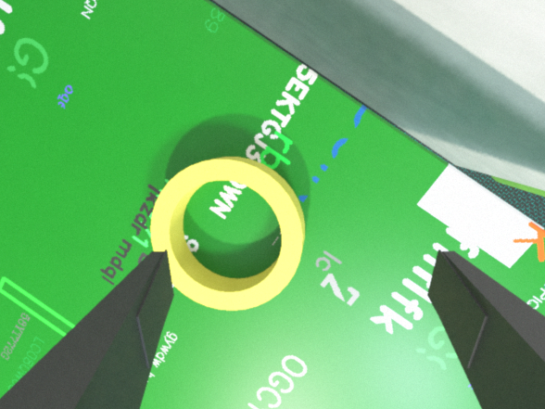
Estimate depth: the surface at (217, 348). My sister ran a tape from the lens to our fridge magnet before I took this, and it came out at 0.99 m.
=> 0.29 m
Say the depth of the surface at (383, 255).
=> 0.26 m
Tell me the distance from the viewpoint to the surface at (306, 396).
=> 0.29 m
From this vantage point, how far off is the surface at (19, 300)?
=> 0.31 m
